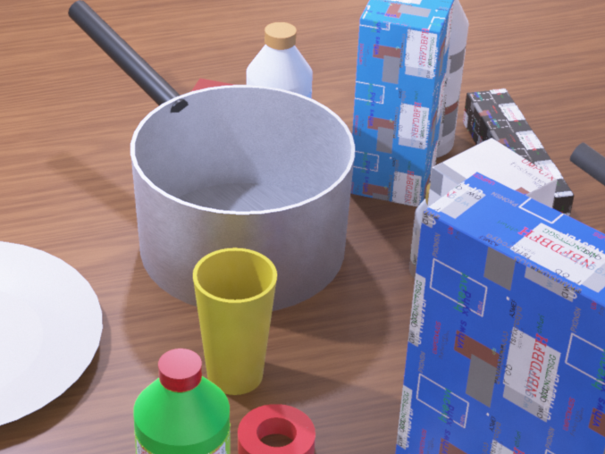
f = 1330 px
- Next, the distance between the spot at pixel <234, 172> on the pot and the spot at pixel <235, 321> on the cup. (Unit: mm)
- Around 308 millimeters.
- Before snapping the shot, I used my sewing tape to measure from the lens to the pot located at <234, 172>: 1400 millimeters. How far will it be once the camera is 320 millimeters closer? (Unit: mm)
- That comes to 1080 millimeters.
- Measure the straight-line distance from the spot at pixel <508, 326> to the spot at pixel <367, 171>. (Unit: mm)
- Straight line: 526 millimeters.
